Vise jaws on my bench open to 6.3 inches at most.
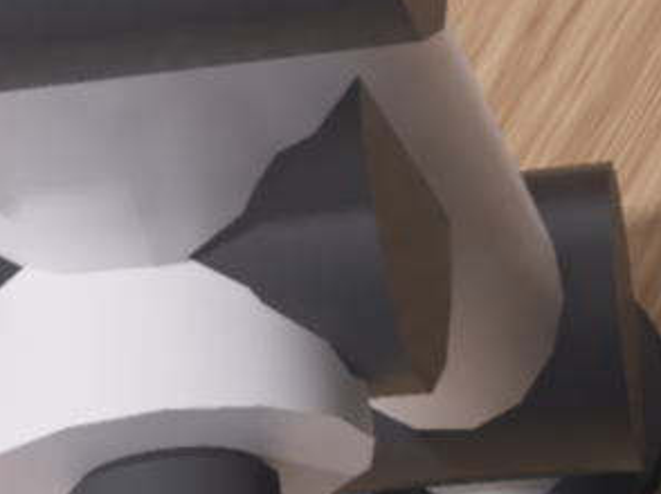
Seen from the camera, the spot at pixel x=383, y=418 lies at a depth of 26.2 inches.
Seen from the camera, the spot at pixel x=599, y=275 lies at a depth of 25.4 inches.
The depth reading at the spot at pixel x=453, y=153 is 17.6 inches.
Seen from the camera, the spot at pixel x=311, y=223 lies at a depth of 14.6 inches.
